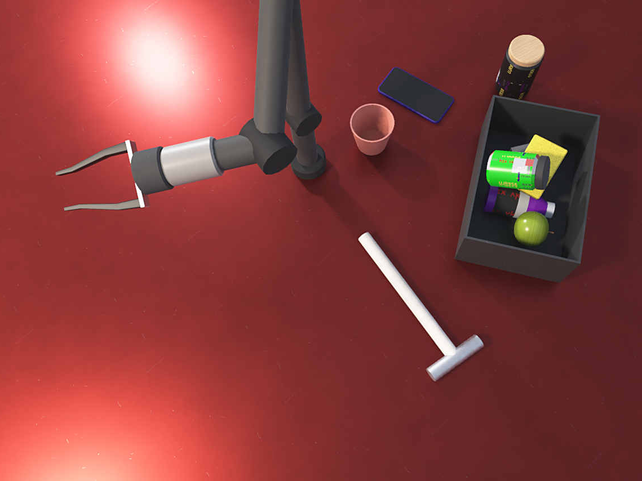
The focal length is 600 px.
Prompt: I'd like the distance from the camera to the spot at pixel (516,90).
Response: 1243 millimeters.

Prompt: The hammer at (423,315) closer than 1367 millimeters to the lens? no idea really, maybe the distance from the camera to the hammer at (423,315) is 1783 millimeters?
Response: Yes.

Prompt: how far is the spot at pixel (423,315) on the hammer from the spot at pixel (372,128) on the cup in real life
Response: 414 millimeters.

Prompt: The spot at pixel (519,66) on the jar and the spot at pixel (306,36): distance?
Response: 479 millimeters.

